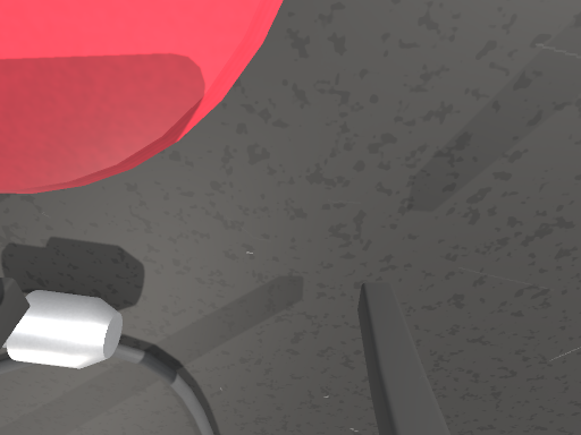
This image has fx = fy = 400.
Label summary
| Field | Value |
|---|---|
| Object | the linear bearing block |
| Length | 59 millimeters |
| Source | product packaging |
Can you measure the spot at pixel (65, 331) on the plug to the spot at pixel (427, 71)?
The distance is about 113 millimeters.

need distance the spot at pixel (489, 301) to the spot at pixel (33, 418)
201 millimeters or so.

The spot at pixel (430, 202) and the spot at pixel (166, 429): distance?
Somewhere around 162 millimeters.

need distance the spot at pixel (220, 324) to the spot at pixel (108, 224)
Looks like 49 millimeters.

